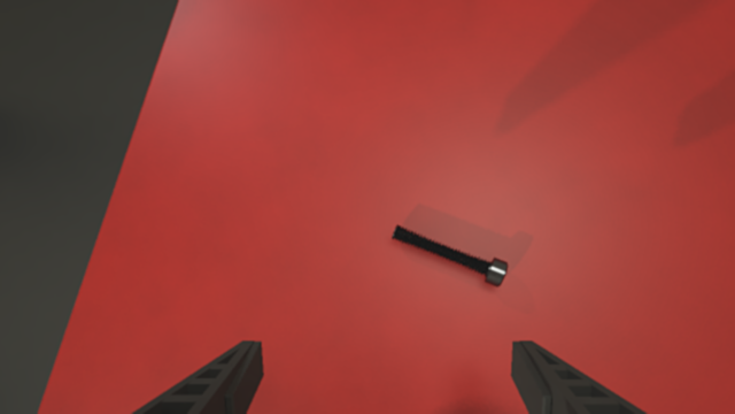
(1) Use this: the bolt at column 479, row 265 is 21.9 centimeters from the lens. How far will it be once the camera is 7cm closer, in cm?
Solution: 14.9cm
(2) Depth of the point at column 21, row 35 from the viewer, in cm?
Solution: 144.5cm
